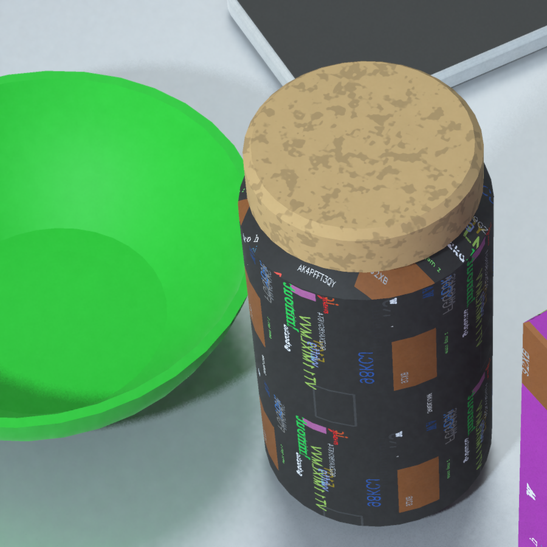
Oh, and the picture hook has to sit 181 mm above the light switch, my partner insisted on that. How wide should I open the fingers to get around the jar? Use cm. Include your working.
Distance from the camera ≈ 60.5 cm
Edge pixels: (249, 305), (493, 281)
Apparent size = √((493 - 249)² + (305 - 281)²) = 245 px
Focal length ≈ 2530 px
Real size = distance from the camera × apparent size / focal length = 60.5 × 245 / 2530 = 5.9 cm
